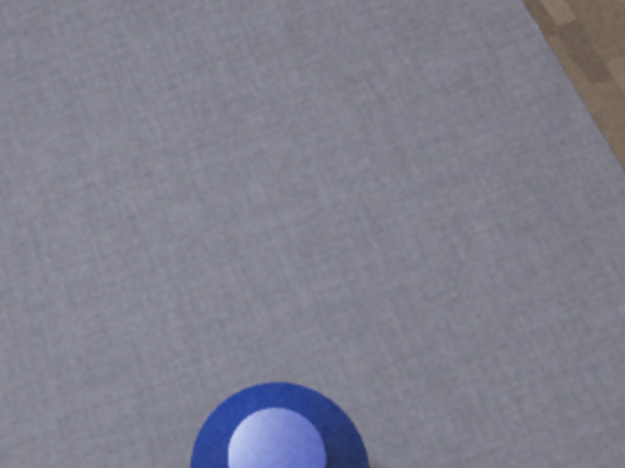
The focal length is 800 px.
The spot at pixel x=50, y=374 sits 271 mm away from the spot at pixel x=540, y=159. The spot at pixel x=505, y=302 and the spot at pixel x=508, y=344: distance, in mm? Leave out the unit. 20
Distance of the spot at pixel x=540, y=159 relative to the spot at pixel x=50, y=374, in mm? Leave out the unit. 271
